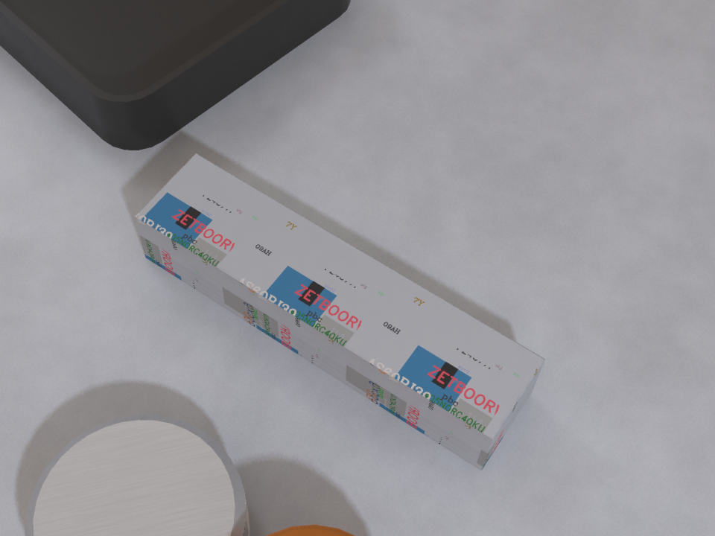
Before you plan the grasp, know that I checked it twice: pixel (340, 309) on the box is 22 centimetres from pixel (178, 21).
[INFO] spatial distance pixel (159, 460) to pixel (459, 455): 12.8 centimetres
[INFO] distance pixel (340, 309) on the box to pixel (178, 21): 22 centimetres
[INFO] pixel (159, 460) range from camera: 41.9 centimetres
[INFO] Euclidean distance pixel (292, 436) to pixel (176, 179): 12.8 centimetres
